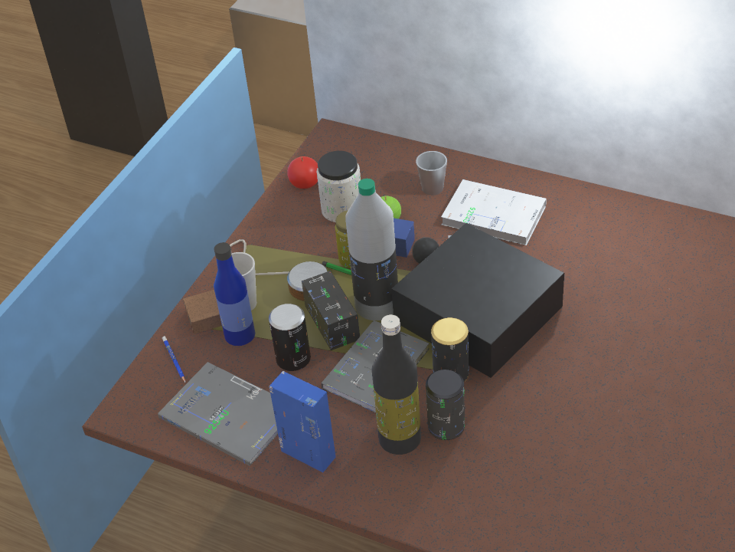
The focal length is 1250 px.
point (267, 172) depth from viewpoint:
3.77m
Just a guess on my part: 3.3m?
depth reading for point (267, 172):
3.77m
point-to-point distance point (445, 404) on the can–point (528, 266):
0.38m
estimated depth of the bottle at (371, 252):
2.3m
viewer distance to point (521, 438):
2.21m
